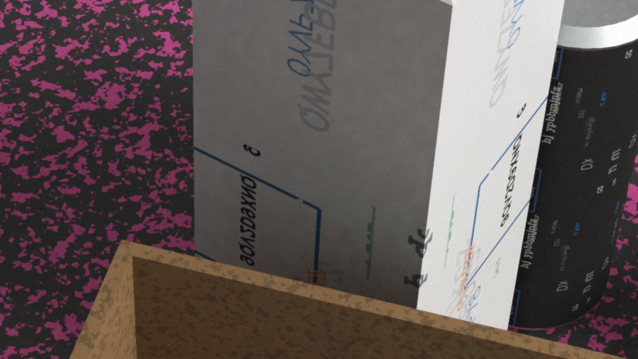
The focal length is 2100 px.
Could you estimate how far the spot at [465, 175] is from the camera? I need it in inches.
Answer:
21.3
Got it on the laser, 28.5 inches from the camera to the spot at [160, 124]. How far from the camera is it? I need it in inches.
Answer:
28.5
